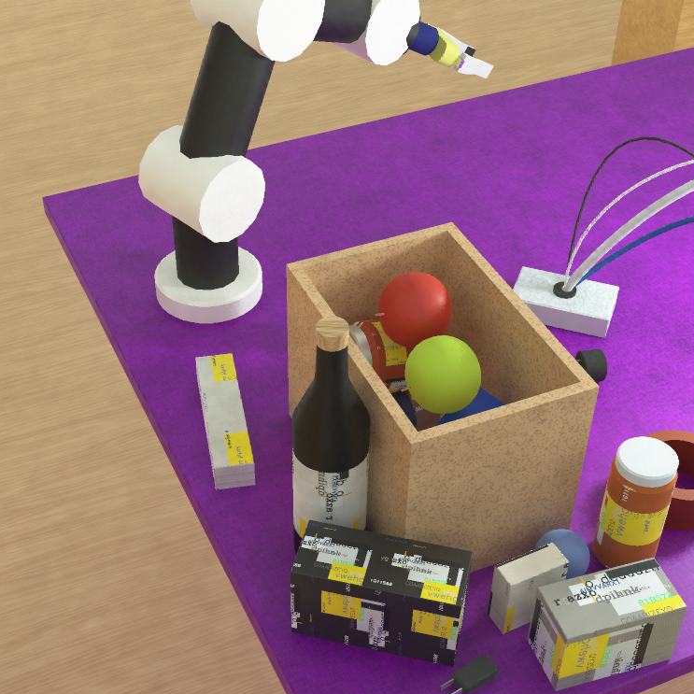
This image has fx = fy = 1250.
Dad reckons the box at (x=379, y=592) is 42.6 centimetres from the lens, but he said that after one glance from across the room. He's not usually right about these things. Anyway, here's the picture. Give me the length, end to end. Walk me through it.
Depth: about 117.5 cm
Edge pixels: (291, 575), (464, 609)
Size in pixels = sqrt((464 - 291)^2 + (609 - 575)^2) = 176 px
True size = depth * size in pixels / focal length = 117.5 * 176 / 1250 = 16.5 cm
